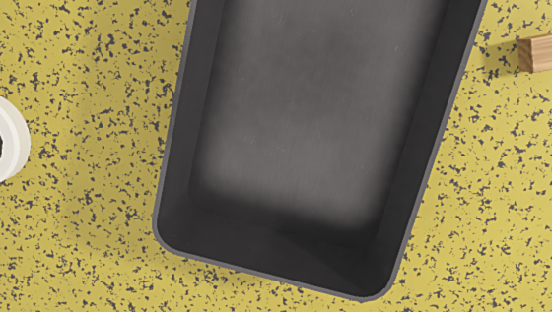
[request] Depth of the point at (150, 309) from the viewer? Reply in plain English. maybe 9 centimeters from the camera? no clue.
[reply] The point at (150, 309) is at a depth of 49.1 centimeters.
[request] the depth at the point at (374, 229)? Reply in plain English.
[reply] Measured from the camera, the point at (374, 229) is 44.2 centimeters away.
